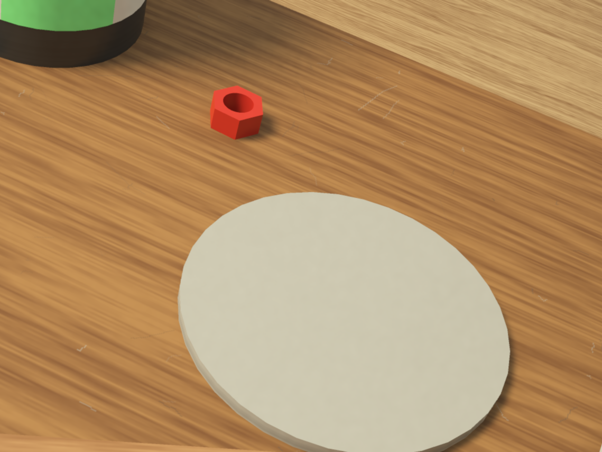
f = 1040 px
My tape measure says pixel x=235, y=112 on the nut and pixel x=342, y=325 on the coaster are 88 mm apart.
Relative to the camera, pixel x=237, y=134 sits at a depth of 341 mm.
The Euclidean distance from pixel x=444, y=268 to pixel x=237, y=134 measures 81 mm.
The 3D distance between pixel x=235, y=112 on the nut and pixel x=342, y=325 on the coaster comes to 88 mm.
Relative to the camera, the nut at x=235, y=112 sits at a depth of 339 mm.
